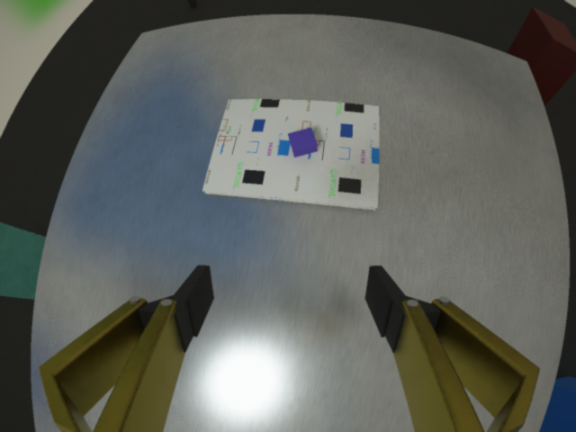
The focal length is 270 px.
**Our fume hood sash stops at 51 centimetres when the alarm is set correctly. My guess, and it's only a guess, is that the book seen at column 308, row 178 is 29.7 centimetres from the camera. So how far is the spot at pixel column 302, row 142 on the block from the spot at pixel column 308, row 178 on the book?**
4.6 centimetres.

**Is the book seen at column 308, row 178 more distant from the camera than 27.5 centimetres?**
Yes.

